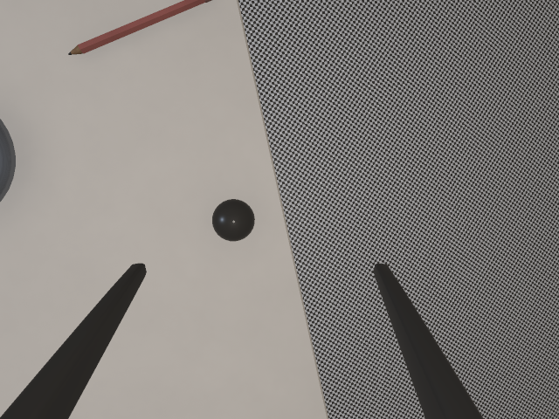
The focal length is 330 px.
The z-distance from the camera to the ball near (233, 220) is 11.4 inches.
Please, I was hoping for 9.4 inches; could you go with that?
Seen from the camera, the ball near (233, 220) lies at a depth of 11.4 inches.
